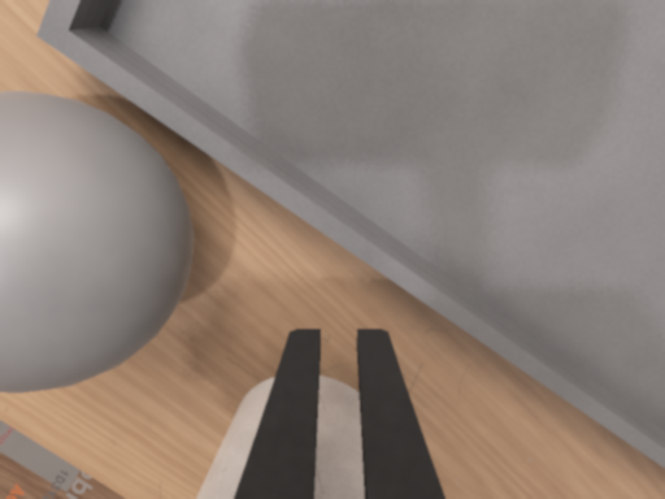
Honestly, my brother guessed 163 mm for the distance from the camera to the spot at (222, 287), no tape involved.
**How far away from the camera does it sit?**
130 mm

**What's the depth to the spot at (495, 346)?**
114 mm

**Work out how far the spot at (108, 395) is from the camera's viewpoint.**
153 mm

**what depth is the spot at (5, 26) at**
102 mm

